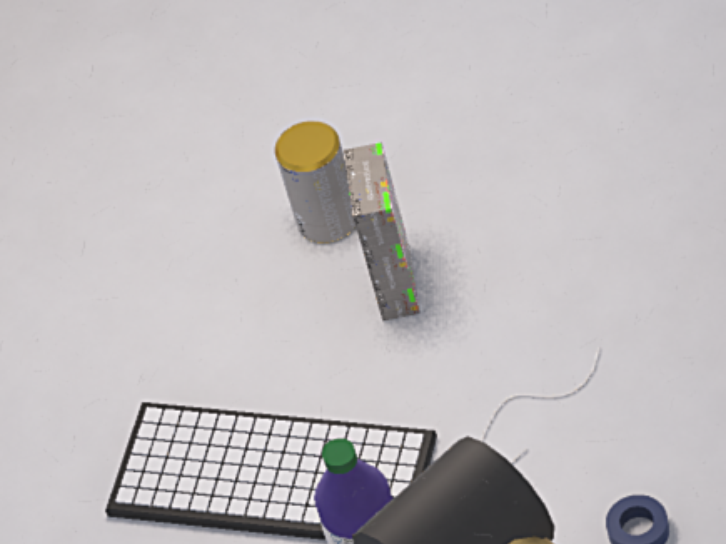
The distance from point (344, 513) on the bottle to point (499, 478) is 0.5 meters.
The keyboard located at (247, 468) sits 3.1 meters from the camera.
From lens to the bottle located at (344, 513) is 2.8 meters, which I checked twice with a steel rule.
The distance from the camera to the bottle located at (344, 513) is 2.8 meters.
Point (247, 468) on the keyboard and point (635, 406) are 0.4 meters apart.
